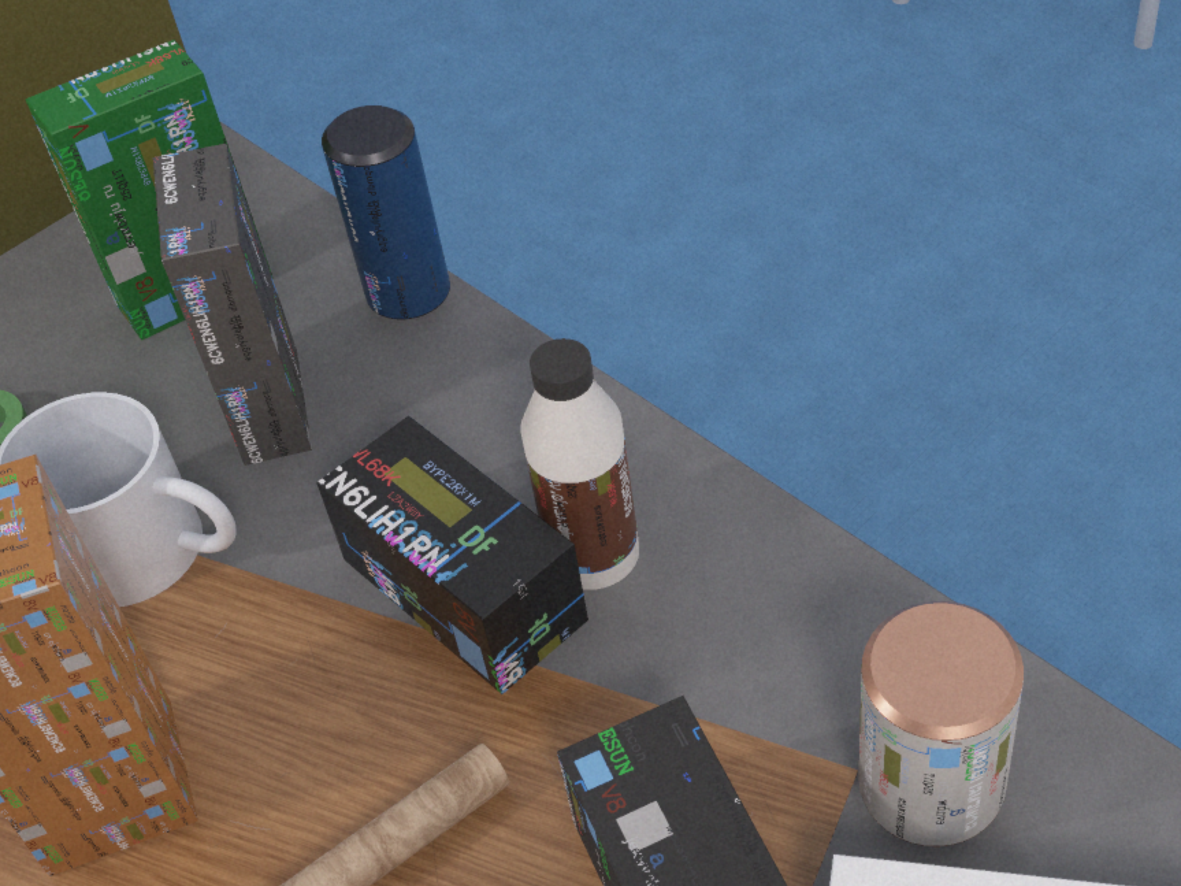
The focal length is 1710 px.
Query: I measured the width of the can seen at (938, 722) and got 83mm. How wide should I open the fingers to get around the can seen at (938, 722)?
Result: 83mm.
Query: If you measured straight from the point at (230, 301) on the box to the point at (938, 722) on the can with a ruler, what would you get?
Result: ~511mm.
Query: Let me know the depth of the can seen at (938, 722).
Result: ~885mm.
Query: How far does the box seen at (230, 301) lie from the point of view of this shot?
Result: ~1054mm.
